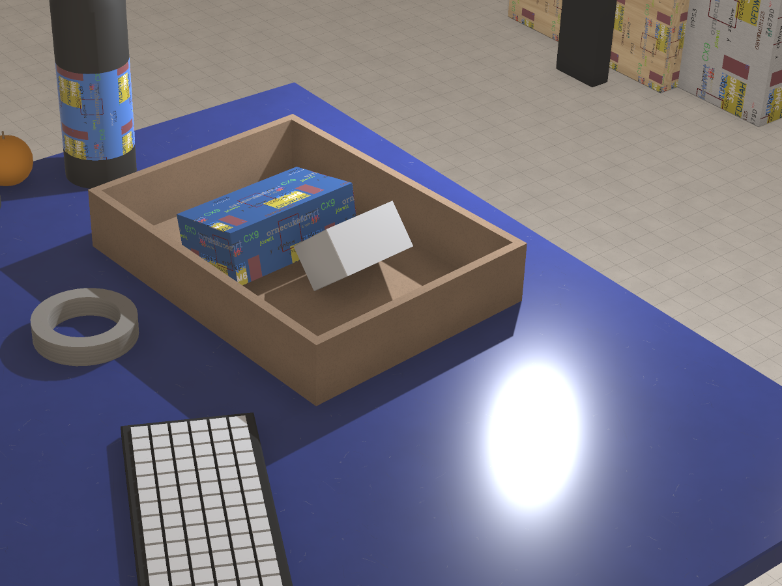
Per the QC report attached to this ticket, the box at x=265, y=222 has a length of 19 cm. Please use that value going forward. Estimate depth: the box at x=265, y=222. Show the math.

Actual span = 19.0 cm (from the question)
Opposite edges: (197, 254), (353, 192)
Span in pixels = √((353 − 197)² + (254 − 192)²) = 168 px
Focal length ≈ 1590 px
Depth = focal length × actual span ÷ span in pixels = 1590 × 19.0 ÷ 168 = 179.8 cm
